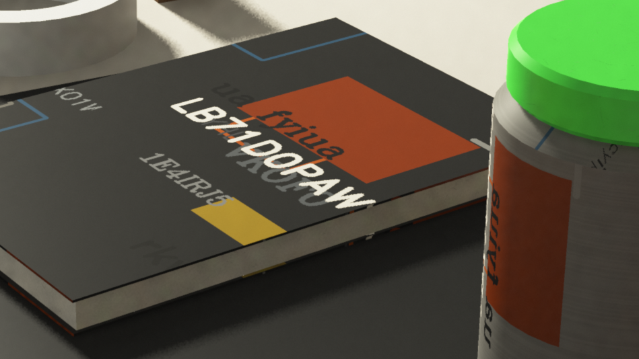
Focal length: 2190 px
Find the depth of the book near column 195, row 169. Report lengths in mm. 793 mm
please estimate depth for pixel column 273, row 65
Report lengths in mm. 882 mm
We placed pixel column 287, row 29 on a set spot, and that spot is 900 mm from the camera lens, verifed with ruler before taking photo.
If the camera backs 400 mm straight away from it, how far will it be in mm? 1300 mm
